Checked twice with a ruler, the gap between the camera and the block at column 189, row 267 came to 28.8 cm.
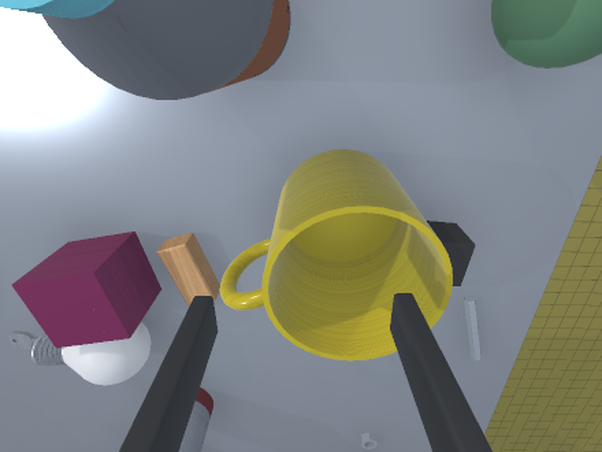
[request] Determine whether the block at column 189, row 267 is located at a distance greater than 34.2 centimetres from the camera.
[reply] Nope.
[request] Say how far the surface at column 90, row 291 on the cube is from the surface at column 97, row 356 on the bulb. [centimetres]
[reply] 7.7 centimetres.
